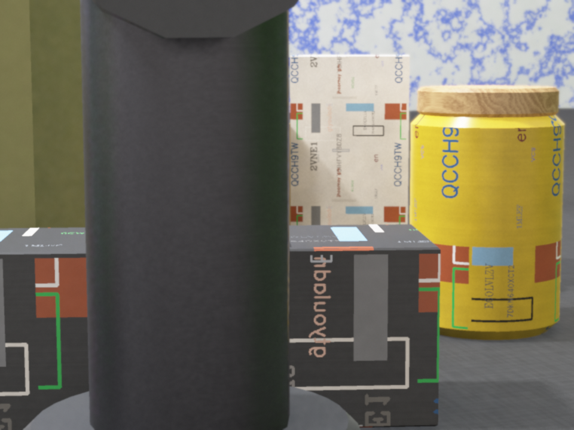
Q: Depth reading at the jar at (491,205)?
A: 63.4 centimetres
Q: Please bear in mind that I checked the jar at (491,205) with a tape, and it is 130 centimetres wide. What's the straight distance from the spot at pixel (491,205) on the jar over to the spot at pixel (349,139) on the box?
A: 15.8 centimetres
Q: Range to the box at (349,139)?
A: 77.1 centimetres
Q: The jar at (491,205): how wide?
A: 130 centimetres can't be right. It looks like about 8.1 centimetres.
